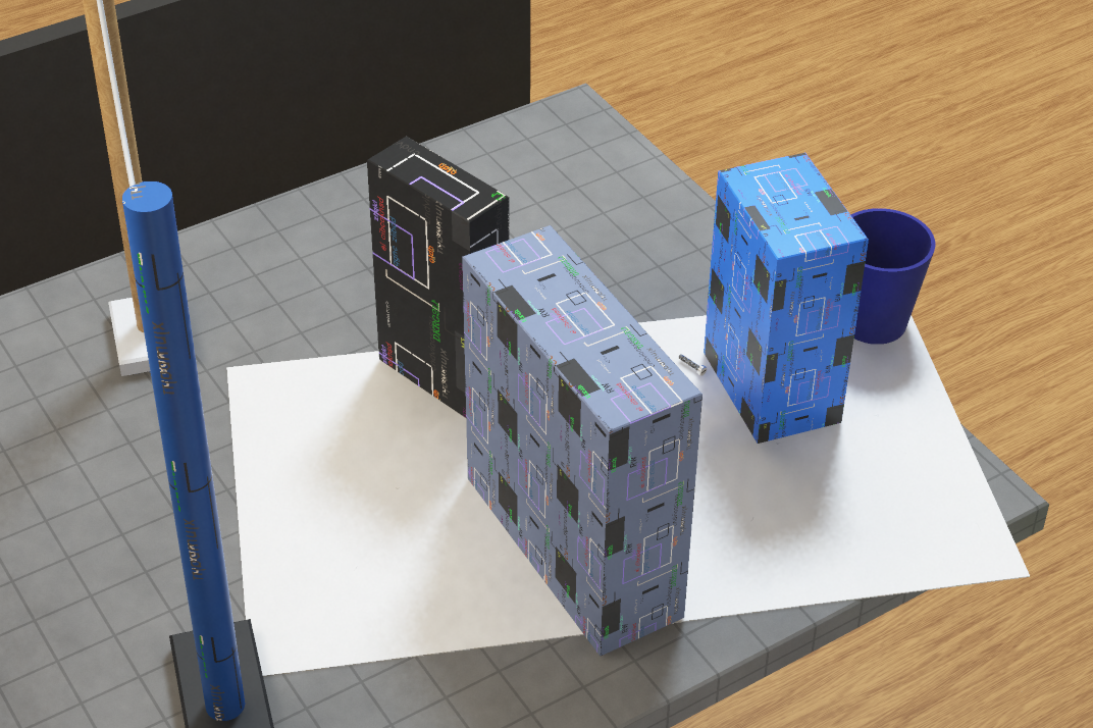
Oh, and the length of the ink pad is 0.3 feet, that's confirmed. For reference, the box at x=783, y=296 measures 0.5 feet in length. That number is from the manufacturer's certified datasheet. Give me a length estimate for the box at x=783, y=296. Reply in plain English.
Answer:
0.5 feet, going by the figure you gave.
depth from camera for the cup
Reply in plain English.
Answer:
It's 3.6 feet away.
